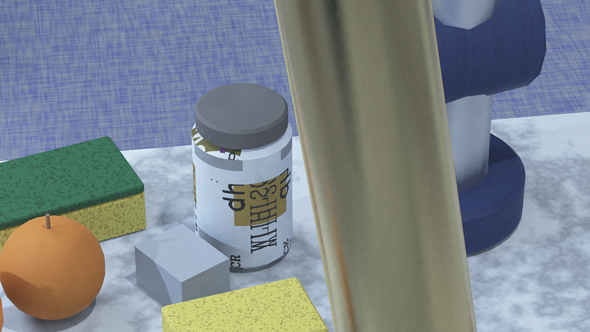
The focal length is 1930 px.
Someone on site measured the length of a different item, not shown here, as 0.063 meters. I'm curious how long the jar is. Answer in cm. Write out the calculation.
Distance ≈ 126.1 cm
Opposite edges: (242, 83), (242, 268)
Apparent size = 268 - 83 = 185 px
Physical size = distance * apparent size / focal length = 126.1 * 185 / 1930 = 12.1 cm
